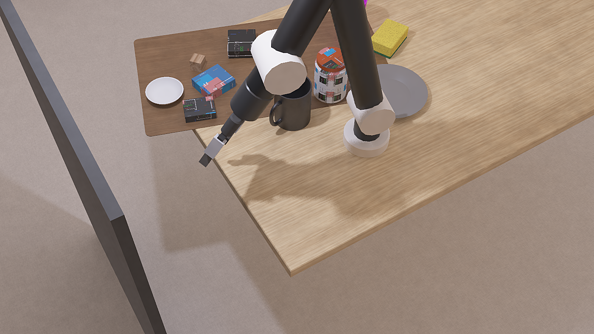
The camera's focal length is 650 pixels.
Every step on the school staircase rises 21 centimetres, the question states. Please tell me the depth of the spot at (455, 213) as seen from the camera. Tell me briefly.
Maybe 220 centimetres.
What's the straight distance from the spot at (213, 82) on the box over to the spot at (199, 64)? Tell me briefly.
Around 7 centimetres.
